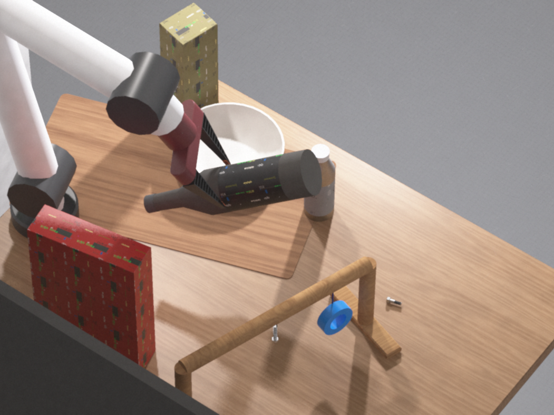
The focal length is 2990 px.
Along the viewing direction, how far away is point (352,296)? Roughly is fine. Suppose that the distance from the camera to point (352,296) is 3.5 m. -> I'll go with the given 3.5 m.
